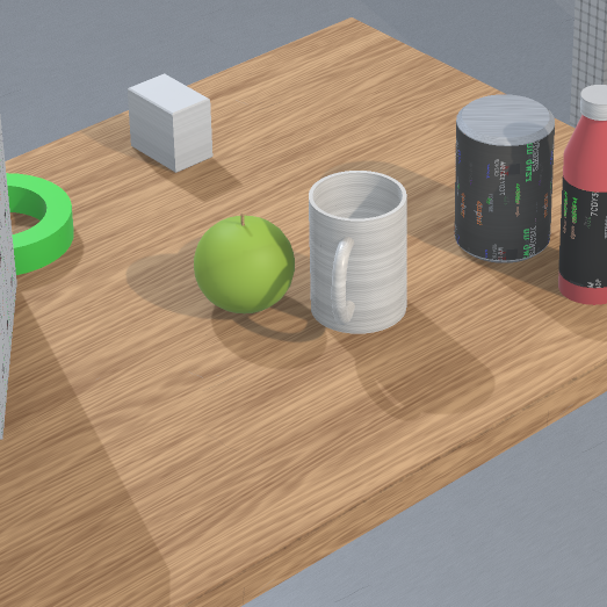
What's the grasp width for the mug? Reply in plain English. My estimate is 0.07 metres.
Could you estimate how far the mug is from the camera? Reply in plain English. Its depth is about 1.79 metres.
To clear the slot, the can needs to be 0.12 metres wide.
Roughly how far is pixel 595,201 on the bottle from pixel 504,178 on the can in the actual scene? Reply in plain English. Just about 0.08 metres.
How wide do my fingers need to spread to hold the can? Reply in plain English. 0.07 metres wide.
